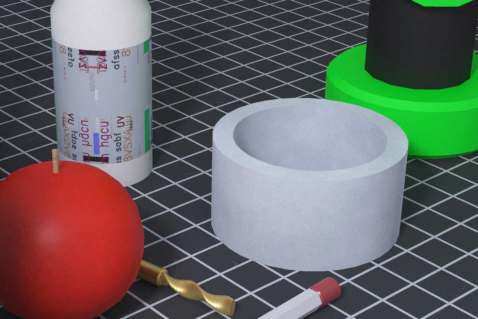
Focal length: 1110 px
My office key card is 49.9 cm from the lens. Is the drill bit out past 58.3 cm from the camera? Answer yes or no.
No
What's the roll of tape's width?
9.3 cm
